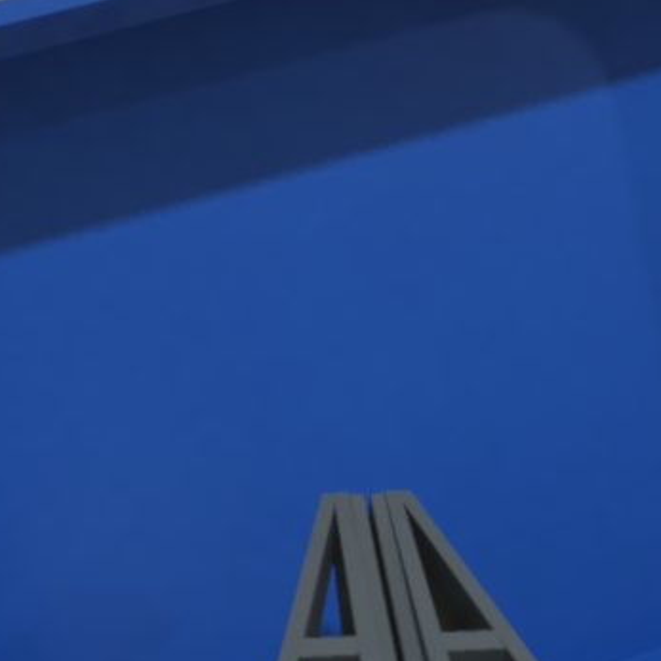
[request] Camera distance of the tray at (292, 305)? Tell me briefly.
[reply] It's roughly 0.115 metres from the lens.
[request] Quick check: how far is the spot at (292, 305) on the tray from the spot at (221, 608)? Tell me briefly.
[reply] I'd say 0.054 metres.
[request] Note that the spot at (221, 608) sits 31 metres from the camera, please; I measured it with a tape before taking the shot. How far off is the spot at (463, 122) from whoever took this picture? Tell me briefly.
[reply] Close to 0.115 metres.
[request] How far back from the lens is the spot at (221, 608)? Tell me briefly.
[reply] I think there's been a mix-up: it looks like 0.125 metres, not 31 metres.
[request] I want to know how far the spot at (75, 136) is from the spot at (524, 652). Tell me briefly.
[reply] Straight line: 0.089 metres.
